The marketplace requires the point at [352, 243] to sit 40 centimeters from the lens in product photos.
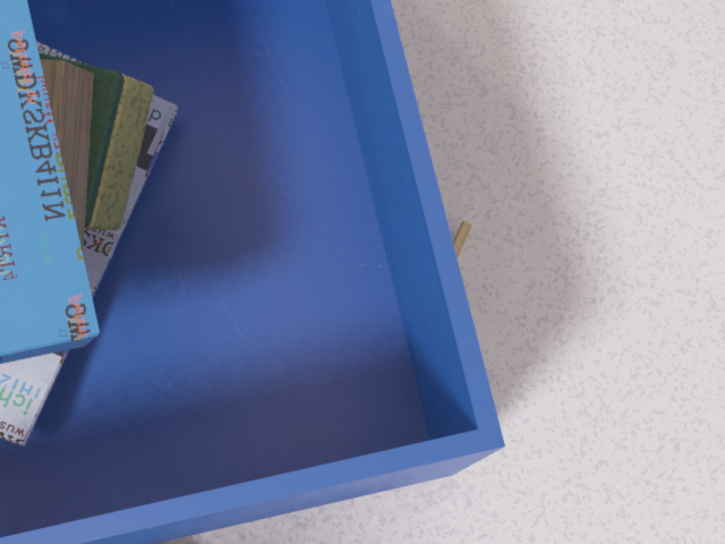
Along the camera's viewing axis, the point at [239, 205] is 46.5 centimeters out.
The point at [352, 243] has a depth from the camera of 46 centimeters.
